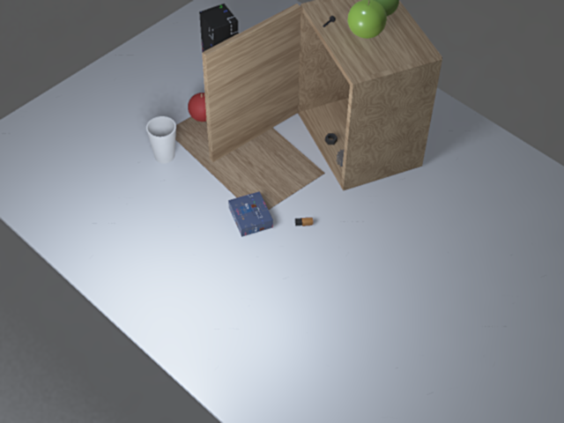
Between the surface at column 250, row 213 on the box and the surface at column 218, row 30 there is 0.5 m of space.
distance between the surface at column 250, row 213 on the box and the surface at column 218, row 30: 0.5 m
